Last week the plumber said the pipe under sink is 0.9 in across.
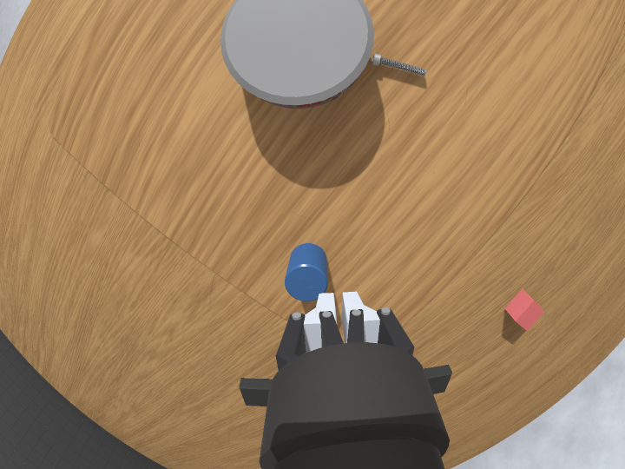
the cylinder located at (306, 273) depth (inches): 6.8
